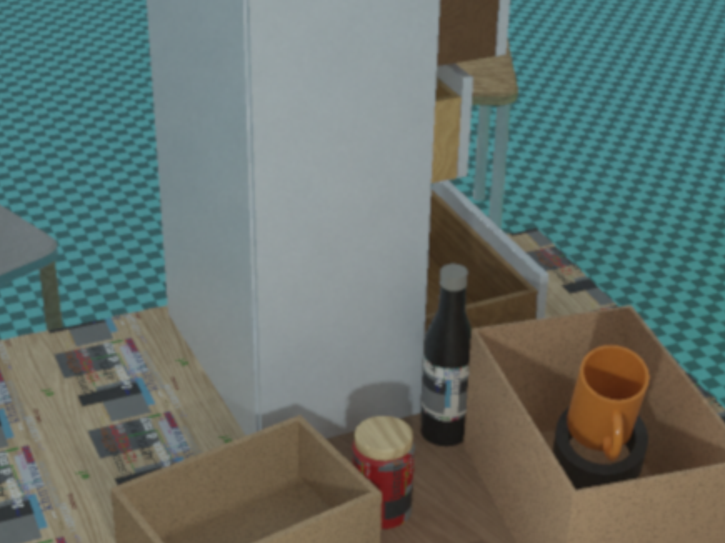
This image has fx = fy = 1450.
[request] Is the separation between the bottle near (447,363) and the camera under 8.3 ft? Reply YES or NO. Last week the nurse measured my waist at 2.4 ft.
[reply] YES
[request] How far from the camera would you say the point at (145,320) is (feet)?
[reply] 6.4 ft
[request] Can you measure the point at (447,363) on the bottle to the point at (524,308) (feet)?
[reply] 0.6 ft
